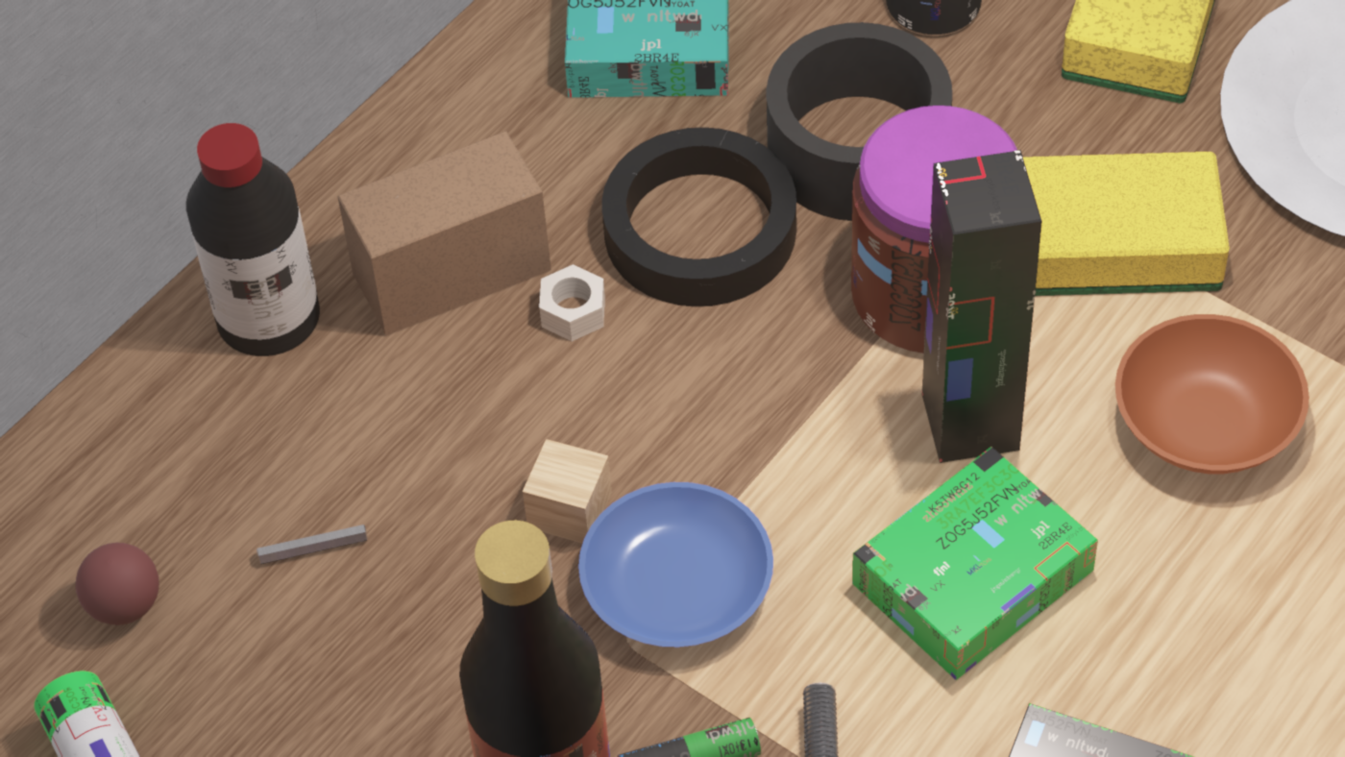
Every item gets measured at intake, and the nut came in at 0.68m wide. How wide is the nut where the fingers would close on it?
Roughly 0.03m. The 0.68m figure must have the wrong number or unit.
